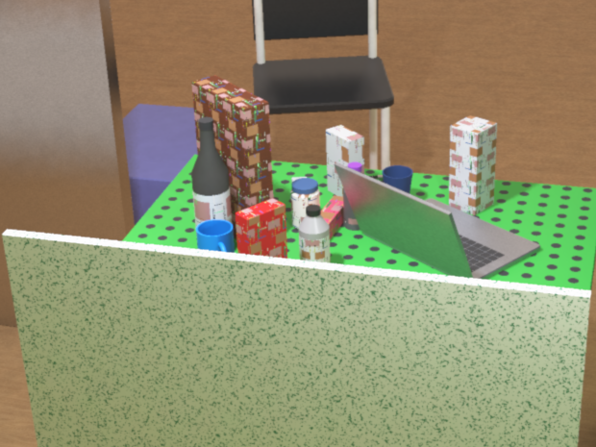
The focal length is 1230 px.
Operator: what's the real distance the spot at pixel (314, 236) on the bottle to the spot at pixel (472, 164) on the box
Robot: 43cm
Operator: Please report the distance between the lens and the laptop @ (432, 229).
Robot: 238cm
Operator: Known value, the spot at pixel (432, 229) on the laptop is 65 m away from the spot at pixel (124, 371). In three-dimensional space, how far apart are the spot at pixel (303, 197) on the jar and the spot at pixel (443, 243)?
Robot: 37cm
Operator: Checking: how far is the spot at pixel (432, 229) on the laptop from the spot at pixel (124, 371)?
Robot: It looks closer to 65cm, so I'd double-check that 65 m.
